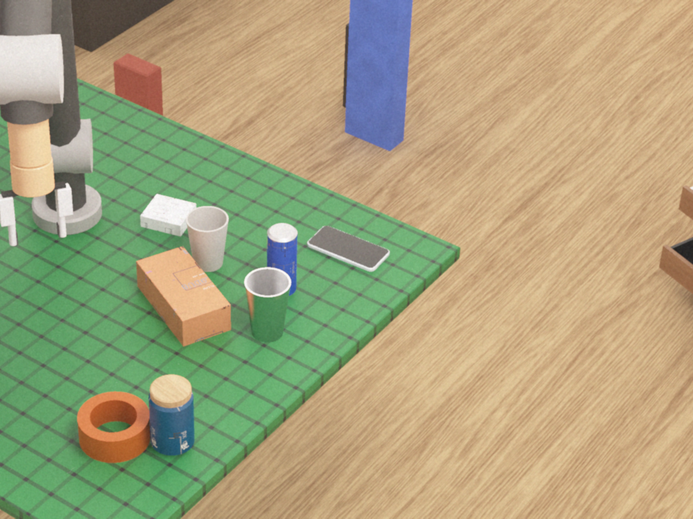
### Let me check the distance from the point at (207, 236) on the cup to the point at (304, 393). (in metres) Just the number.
0.36

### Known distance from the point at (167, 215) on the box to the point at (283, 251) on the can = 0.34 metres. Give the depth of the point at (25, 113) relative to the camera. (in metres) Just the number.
2.7

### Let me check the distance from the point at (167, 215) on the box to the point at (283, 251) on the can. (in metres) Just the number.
0.34

